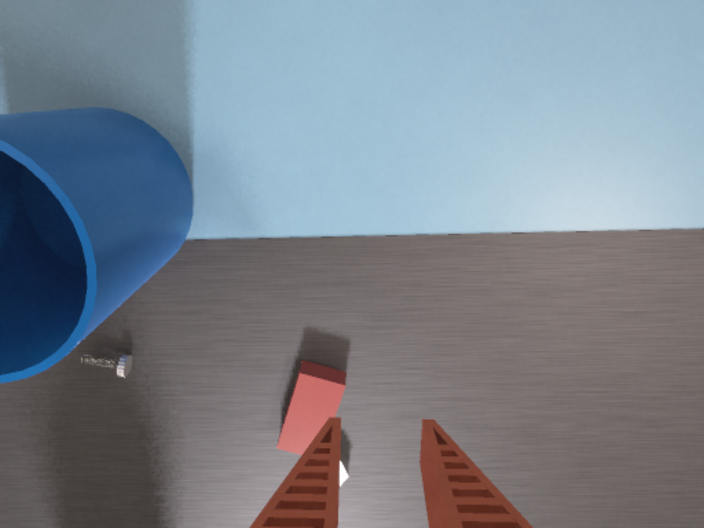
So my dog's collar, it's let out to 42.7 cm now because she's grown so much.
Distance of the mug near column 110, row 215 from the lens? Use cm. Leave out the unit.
18.6
